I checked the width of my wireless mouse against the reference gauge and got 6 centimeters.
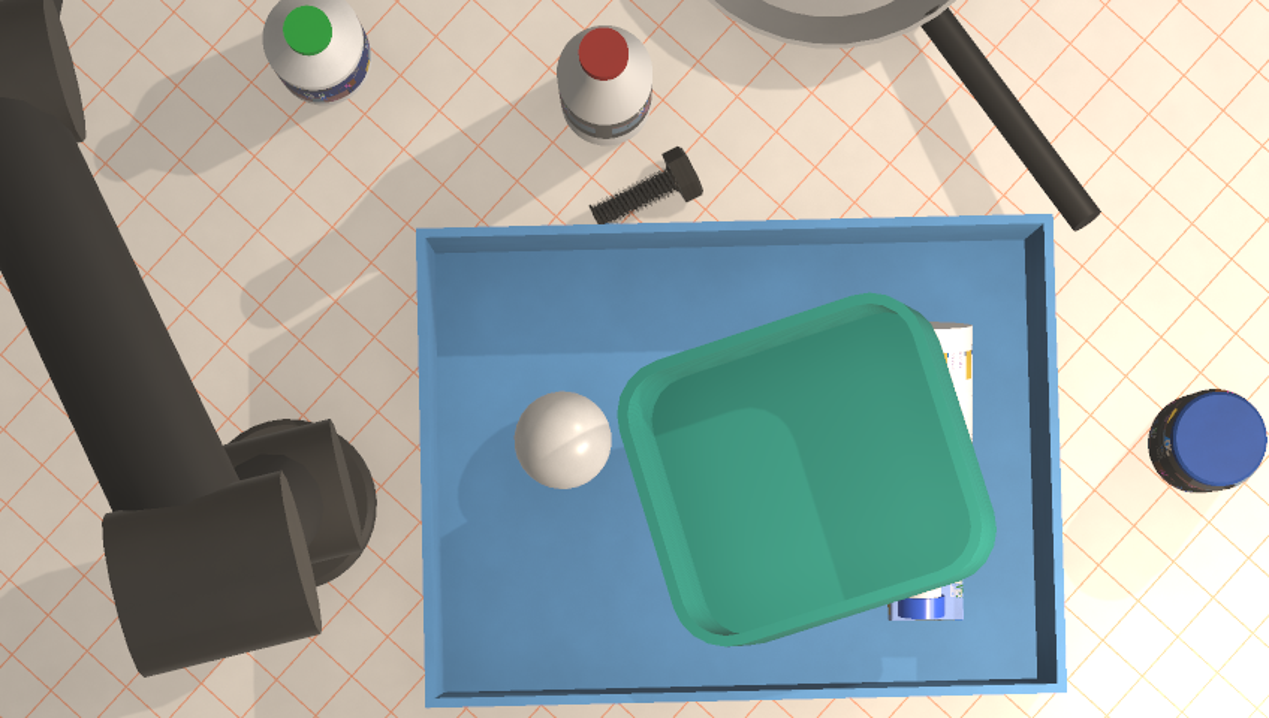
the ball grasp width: 6 centimeters
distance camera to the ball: 239 centimeters
